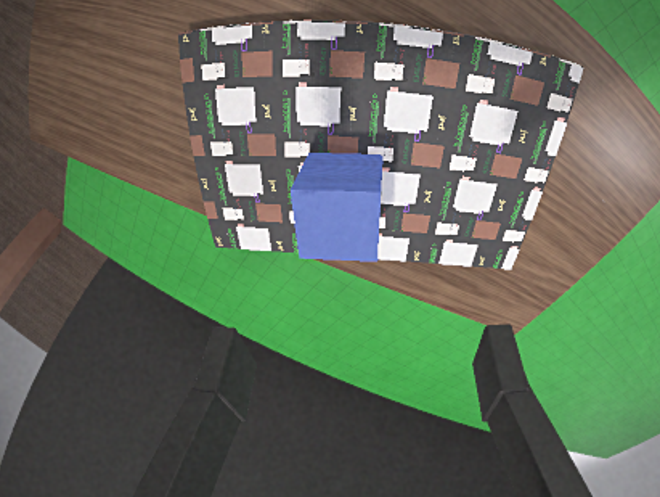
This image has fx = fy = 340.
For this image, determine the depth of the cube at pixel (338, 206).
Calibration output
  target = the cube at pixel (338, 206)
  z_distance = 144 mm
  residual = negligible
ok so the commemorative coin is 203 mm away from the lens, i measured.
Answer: 144 mm
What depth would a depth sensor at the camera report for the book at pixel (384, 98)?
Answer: approx. 147 mm
